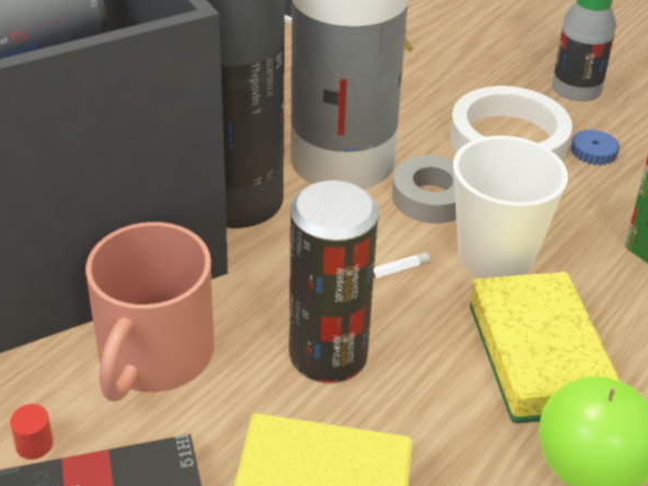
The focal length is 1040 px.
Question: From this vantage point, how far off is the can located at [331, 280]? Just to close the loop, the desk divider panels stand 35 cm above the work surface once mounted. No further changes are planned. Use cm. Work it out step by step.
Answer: Actual size ≈ 5.1 cm
Edge pixels: (290, 281), (373, 283)
Apparent size = √((373 - 290)² + (283 - 281)²) = 83 px
Distance = focal length × actual size / apparent size = 1040 × 5.1 / 83 = 63.9 cm
